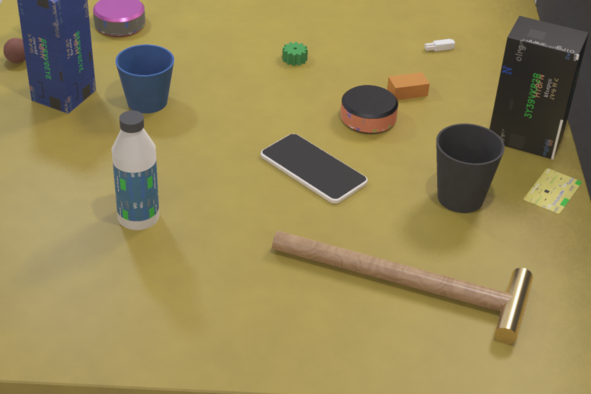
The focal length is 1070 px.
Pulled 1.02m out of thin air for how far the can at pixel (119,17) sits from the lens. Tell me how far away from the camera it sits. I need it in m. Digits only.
1.75
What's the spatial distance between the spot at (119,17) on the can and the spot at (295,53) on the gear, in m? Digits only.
0.3
